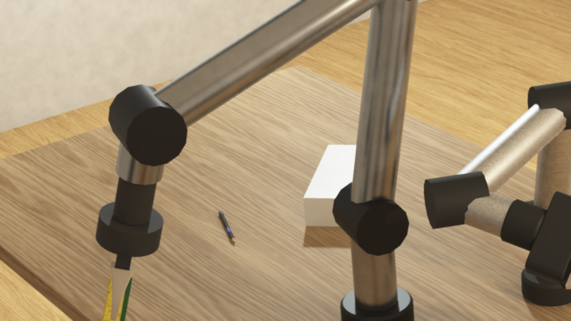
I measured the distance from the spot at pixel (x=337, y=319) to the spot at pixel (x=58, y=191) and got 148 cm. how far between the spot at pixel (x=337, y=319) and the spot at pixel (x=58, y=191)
148 cm

